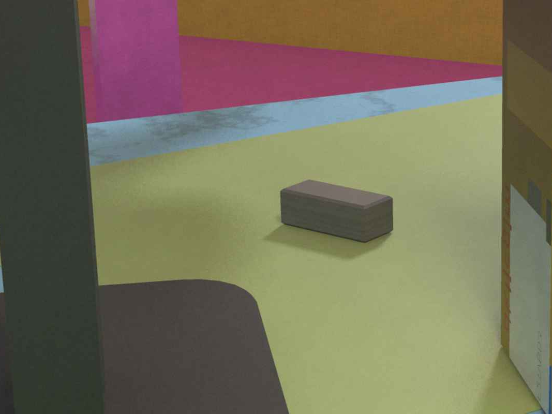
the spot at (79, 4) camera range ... 492.9cm.
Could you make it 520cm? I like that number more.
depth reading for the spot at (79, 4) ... 492.9cm.
